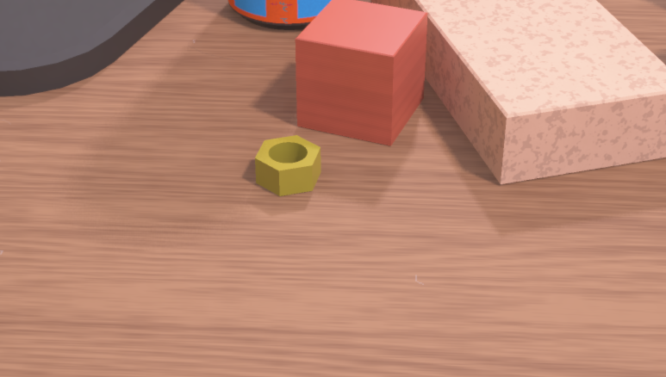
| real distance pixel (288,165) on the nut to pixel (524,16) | 11.3 cm |
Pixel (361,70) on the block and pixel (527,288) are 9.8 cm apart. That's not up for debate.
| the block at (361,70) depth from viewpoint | 39.9 cm |
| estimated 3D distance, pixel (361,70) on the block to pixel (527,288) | 9.8 cm |
